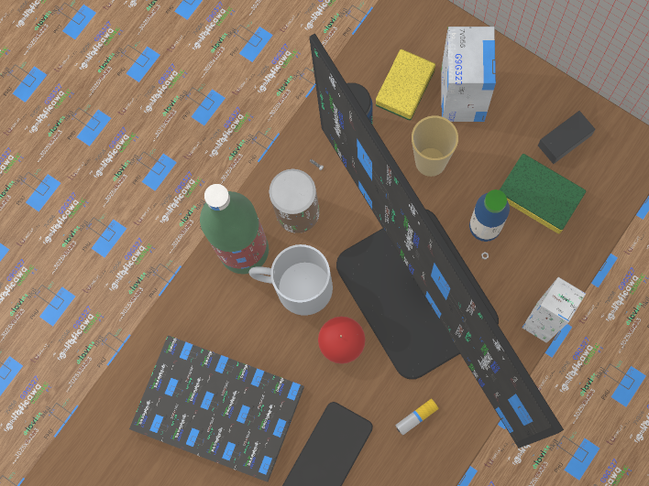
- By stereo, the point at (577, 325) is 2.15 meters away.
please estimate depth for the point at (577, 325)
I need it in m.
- That's given as 2.15 meters.
